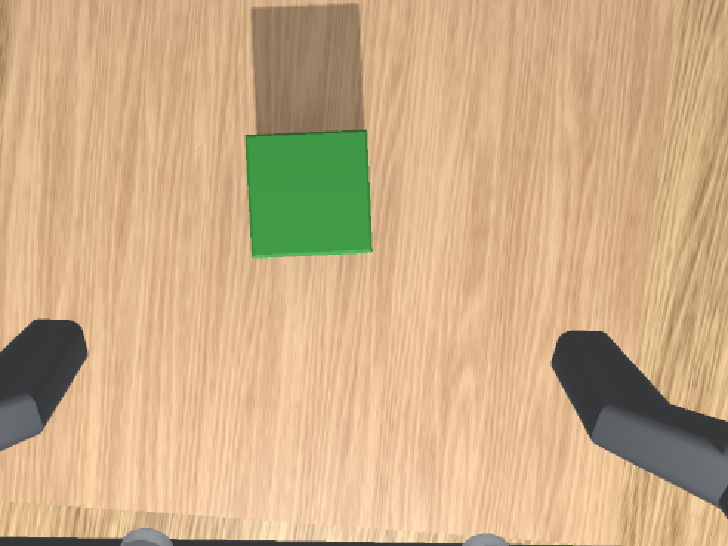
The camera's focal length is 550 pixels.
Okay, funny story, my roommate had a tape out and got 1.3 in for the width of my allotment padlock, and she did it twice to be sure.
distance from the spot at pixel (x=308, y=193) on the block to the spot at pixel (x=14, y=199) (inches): 5.4
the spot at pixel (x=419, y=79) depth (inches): 9.6
